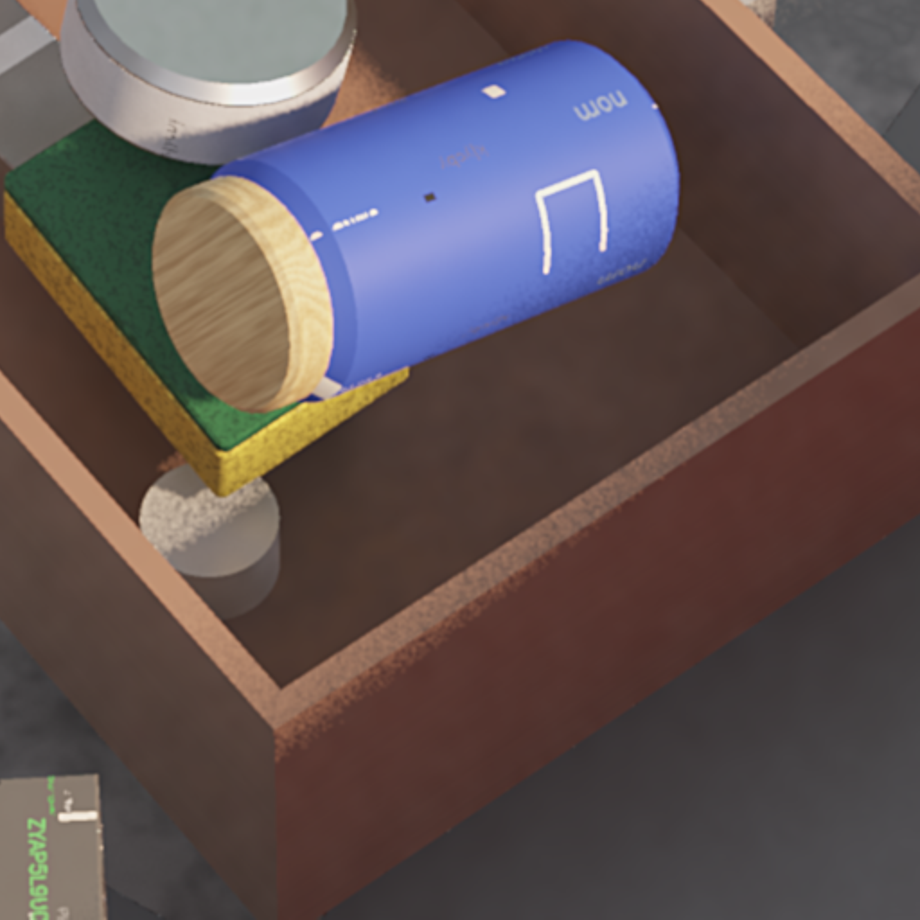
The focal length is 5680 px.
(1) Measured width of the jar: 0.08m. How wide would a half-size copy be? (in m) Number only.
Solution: 0.04
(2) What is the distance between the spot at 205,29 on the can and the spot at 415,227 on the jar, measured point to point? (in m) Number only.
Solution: 0.12
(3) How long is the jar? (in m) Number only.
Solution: 0.18
